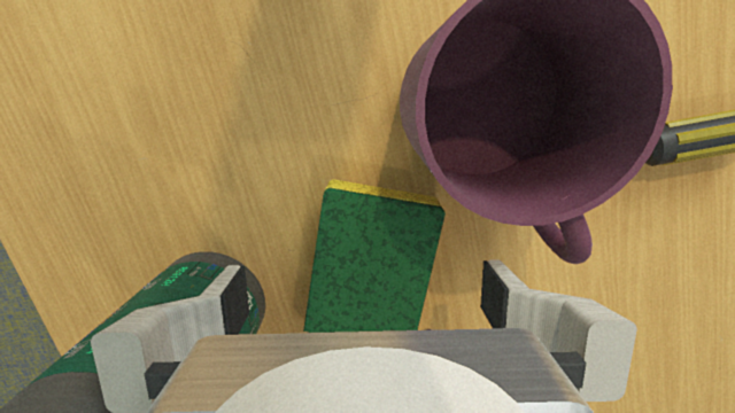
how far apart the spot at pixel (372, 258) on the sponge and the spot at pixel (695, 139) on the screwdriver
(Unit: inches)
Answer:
6.8 in
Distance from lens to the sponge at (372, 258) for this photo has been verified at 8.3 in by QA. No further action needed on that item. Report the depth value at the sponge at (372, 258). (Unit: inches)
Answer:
8.3 in
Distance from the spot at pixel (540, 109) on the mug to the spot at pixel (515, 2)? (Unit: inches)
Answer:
2.7 in
